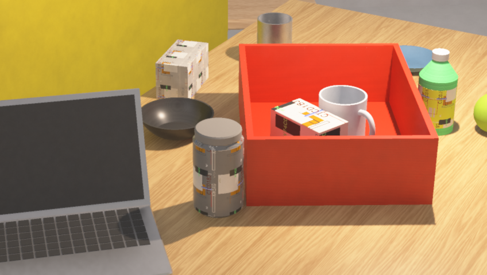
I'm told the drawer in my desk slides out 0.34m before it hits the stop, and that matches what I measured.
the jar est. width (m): 0.08
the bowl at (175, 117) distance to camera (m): 2.05
